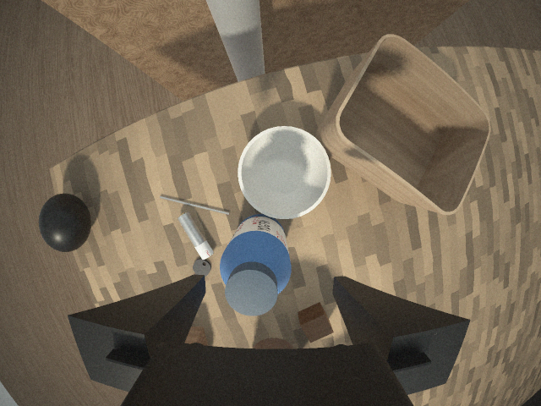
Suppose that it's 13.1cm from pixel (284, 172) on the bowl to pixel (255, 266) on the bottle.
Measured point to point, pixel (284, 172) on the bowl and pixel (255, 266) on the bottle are 13.1cm apart.
